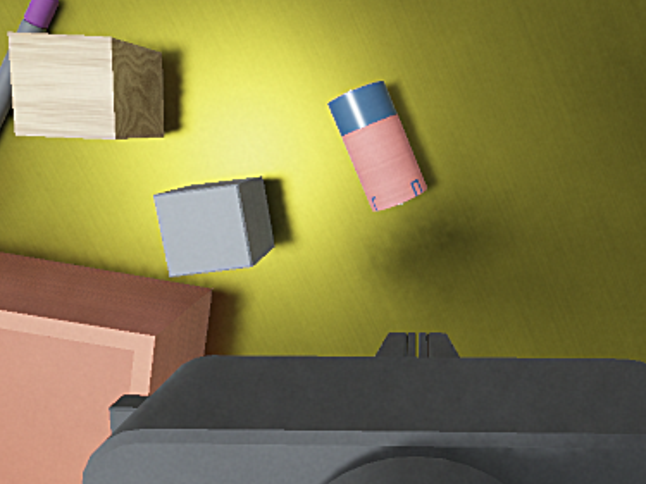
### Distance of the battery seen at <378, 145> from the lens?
193 mm

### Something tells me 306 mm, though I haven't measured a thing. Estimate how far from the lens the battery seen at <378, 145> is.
193 mm

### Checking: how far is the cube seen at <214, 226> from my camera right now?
204 mm

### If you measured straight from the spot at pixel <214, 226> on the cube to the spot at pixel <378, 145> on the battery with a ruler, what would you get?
73 mm

